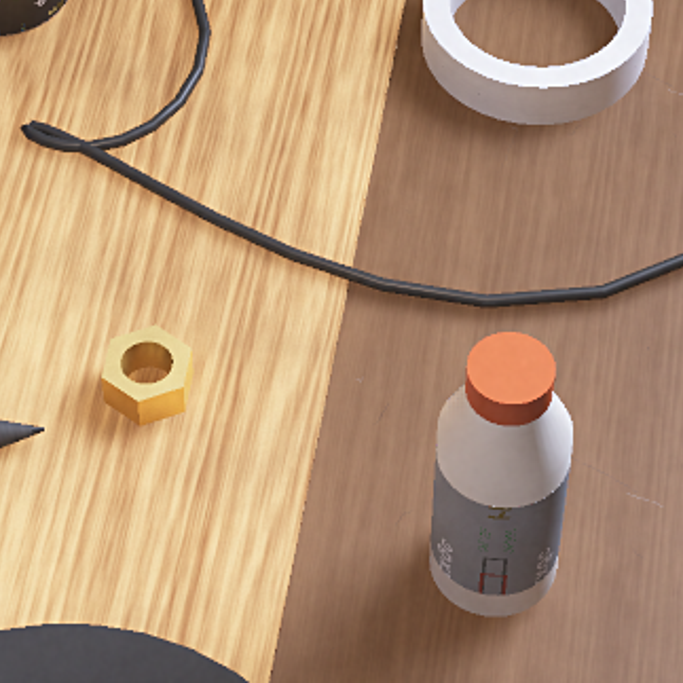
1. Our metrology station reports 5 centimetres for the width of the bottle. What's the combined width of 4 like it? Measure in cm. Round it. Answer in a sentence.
It works out to 20 centimetres.
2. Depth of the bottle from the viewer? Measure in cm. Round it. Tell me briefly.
98 centimetres.
